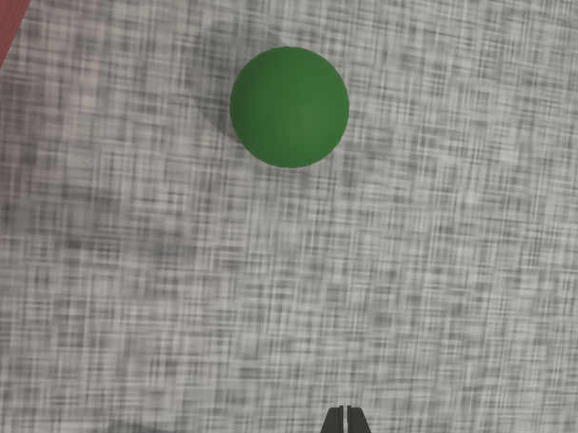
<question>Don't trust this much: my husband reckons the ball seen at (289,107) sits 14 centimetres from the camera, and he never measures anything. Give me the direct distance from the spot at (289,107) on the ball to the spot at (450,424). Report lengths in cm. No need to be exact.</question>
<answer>15</answer>
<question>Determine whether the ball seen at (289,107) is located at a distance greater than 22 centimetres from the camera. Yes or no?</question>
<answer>no</answer>
